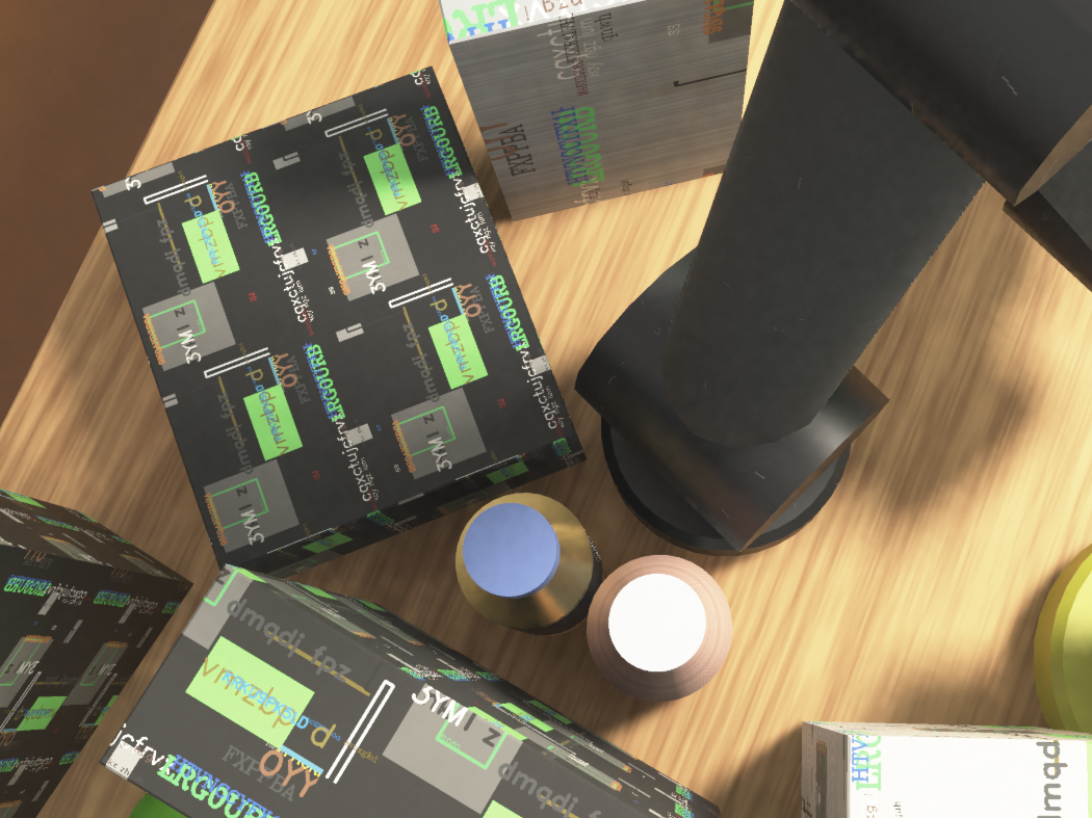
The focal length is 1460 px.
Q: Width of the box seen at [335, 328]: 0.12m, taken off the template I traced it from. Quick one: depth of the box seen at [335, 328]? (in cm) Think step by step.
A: True size ≈ 12.0 cm (from the question)
Opposite edges: (160, 394), (510, 266)
Size in pixels = √((510 - 160)² + (394 - 266)²) = 373 px
Depth = focal length · true size / size in pixels = 1460 · 12.0 / 373 = 47.0 cm
